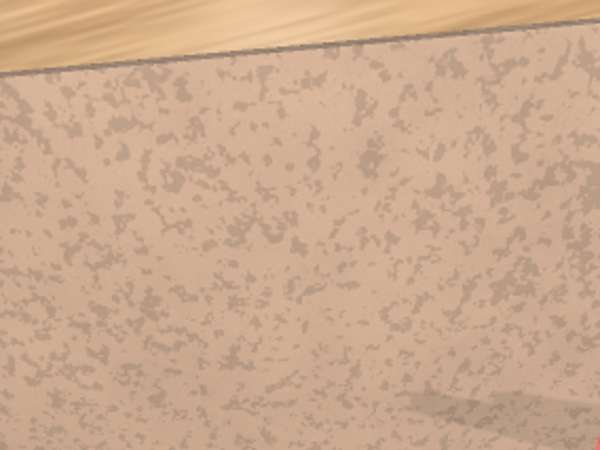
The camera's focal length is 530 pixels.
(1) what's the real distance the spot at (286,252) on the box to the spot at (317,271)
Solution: 10 millimetres.
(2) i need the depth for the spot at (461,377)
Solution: 161 millimetres.
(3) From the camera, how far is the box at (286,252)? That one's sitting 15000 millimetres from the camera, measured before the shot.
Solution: About 145 millimetres, going by the photo. Is 15000 millimetres a typo?
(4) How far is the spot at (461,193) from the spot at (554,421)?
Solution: 89 millimetres.
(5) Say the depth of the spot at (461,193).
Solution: 142 millimetres.
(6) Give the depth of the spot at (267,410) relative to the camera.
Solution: 164 millimetres.
